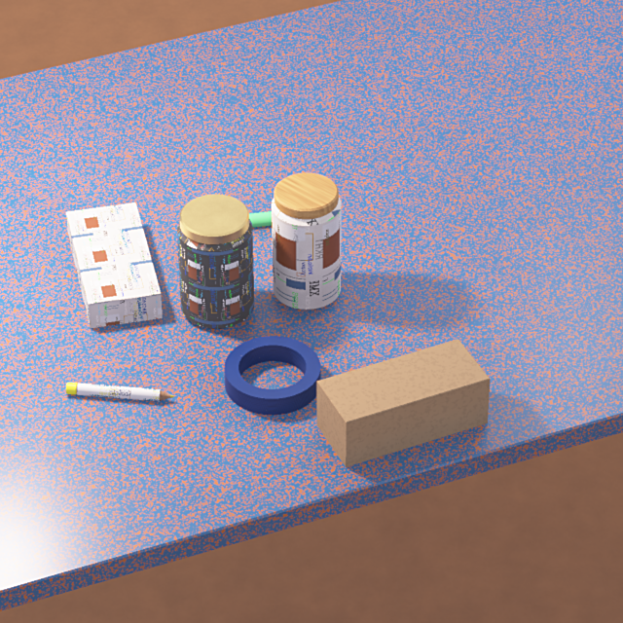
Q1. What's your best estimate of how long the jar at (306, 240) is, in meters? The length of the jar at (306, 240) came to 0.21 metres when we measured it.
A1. 0.21

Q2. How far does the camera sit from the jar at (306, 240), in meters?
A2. 3.57

